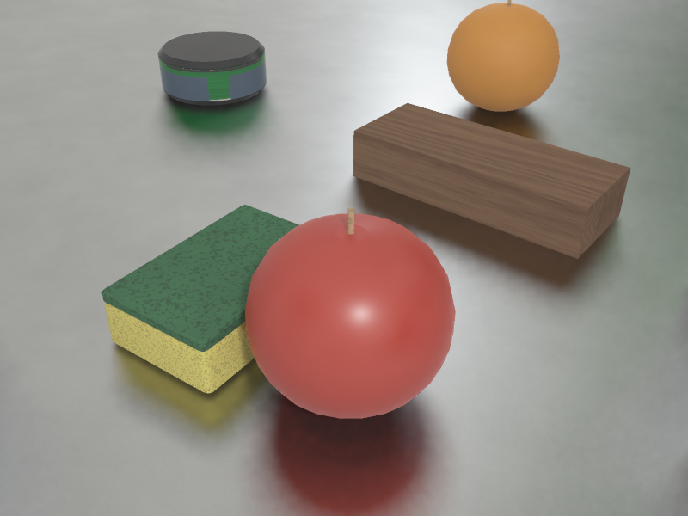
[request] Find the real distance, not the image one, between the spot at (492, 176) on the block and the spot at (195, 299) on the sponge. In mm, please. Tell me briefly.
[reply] 187 millimeters
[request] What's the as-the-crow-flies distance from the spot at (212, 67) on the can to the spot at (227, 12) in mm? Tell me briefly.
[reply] Around 266 millimeters, point to point.
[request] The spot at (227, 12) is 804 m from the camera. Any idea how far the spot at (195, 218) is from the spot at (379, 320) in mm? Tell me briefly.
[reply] Estimated: 211 millimeters.
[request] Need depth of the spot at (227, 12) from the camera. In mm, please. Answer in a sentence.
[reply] I think there's been a mix-up: it looks like 804 millimeters, not 804 m.
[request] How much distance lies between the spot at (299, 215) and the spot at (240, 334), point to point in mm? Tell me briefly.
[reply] Straight line: 139 millimeters.
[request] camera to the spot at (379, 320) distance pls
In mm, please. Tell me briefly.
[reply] 263 millimeters.
